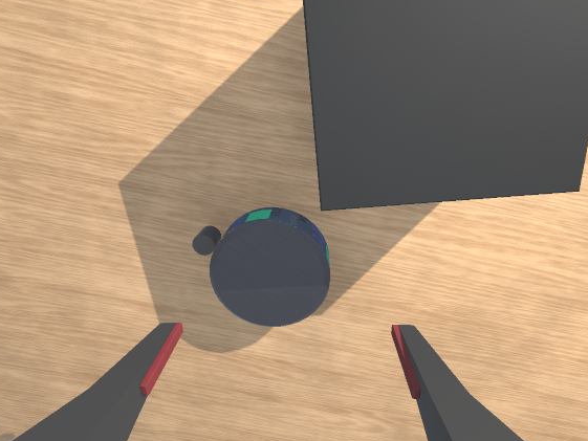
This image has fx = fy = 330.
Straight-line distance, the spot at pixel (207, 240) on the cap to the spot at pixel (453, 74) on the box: 0.184 m.
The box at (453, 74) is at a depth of 0.128 m.
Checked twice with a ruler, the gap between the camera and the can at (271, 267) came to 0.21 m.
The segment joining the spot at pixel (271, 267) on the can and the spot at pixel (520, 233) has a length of 0.174 m.
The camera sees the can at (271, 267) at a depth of 0.21 m.
